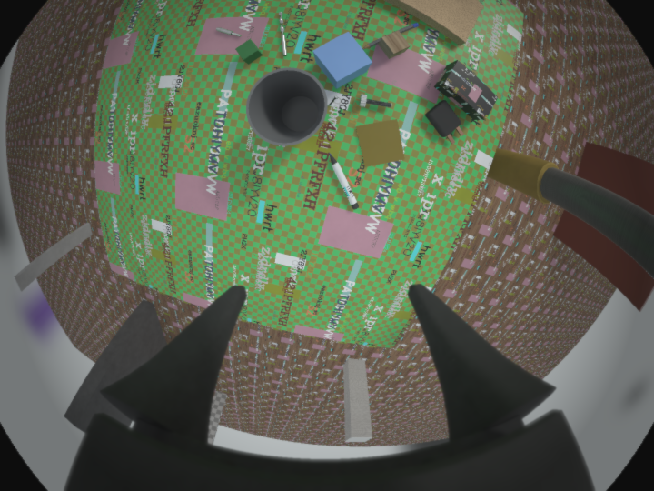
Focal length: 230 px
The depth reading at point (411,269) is 424 mm.
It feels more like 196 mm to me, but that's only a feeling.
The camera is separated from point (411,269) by 424 mm.
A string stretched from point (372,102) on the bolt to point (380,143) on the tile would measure 64 mm.
